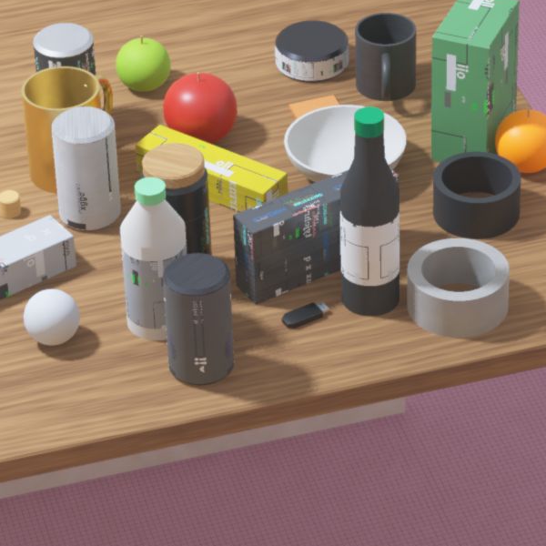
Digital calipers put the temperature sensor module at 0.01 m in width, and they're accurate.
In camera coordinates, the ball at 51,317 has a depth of 2.86 m.
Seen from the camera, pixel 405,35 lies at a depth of 3.24 m.
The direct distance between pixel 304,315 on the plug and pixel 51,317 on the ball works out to 0.26 m.
